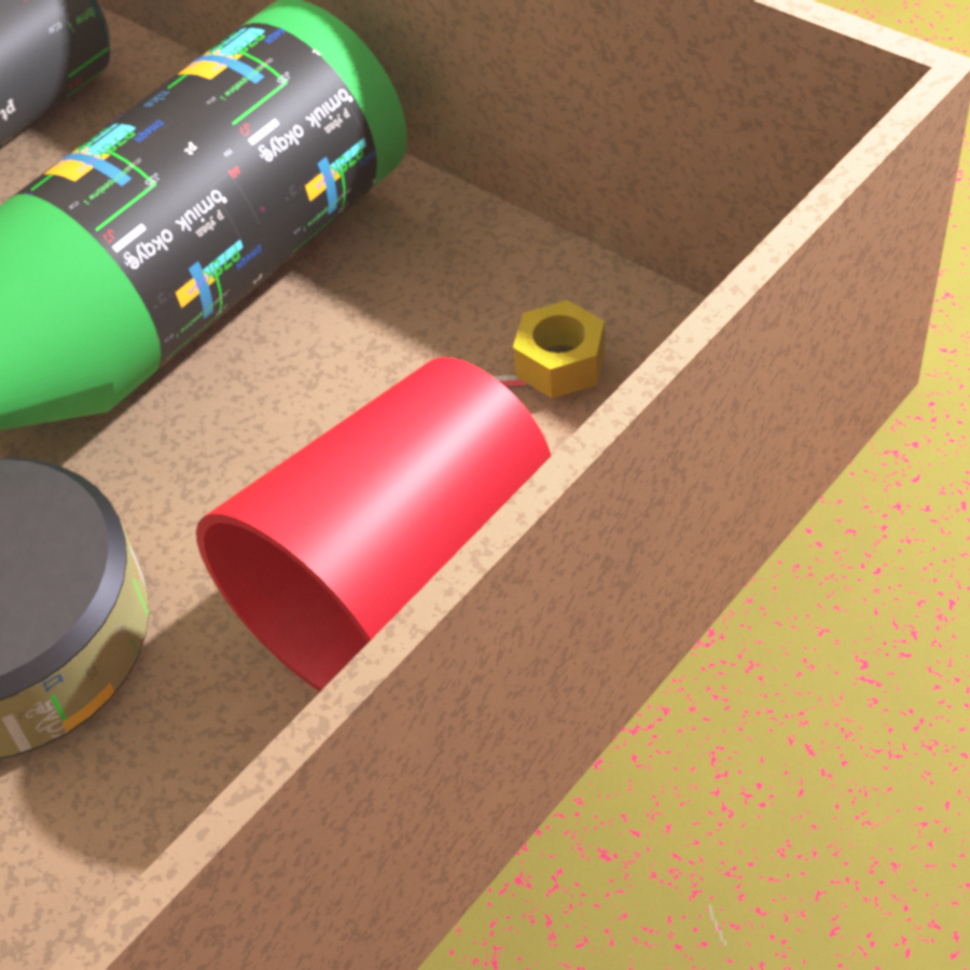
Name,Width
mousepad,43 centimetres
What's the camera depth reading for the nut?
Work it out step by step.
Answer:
Actual size: about 2.7 cm
Endpoints: (514, 349), (604, 349)
Apparent size = 604 - 514 = 90 px
Focal length: about 1680 px
Depth = focal length * actual size / apparent size = 1680 * 2.7 / 90 = 50.4 cm
